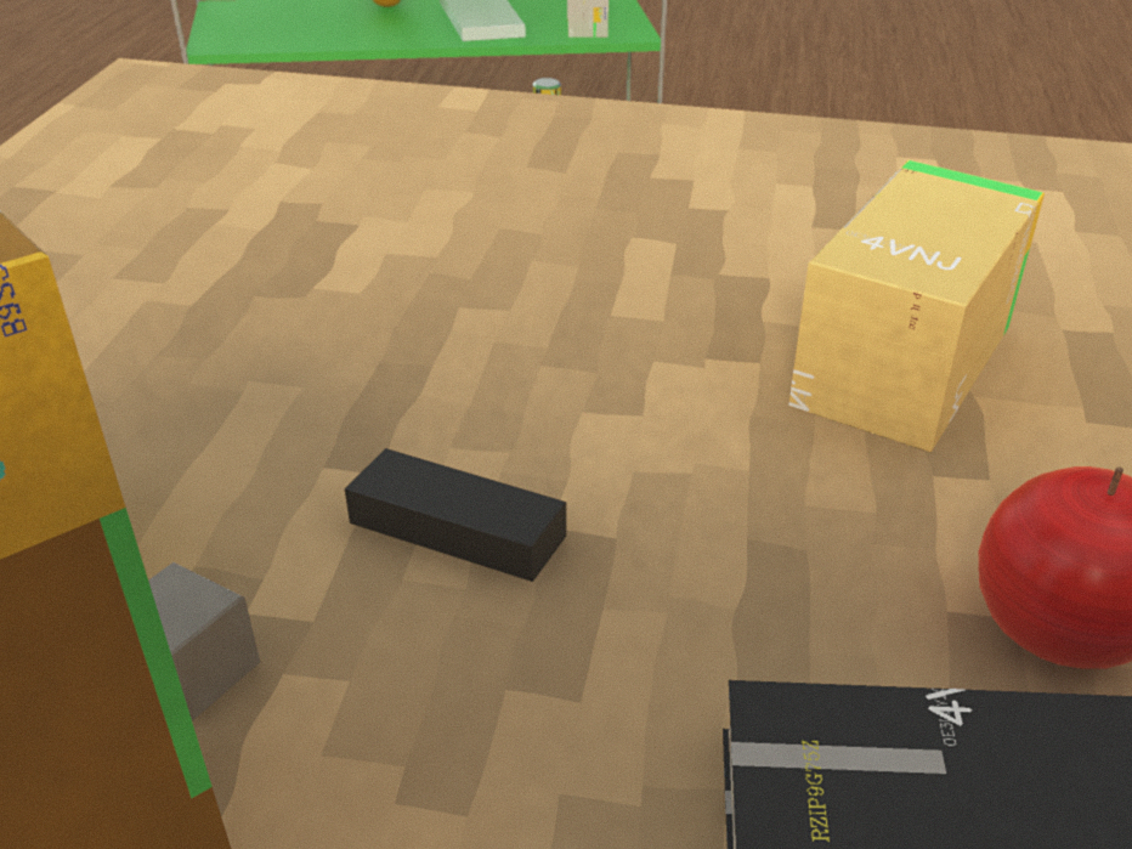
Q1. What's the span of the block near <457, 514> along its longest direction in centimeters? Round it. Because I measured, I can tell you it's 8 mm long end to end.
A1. 8 mm can't be right. It looks like about 8 centimetres.

